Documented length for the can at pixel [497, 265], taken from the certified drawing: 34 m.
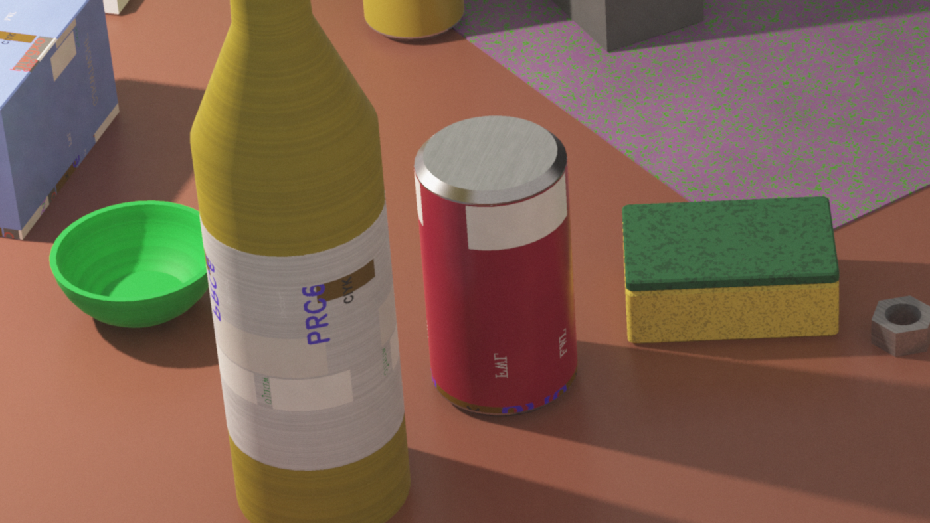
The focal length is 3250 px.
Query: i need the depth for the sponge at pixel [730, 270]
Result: 1.46 m from the camera.
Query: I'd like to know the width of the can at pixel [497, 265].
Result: Just about 0.07 m.
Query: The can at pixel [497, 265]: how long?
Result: 34 m can't be right. It looks like about 0.13 m.
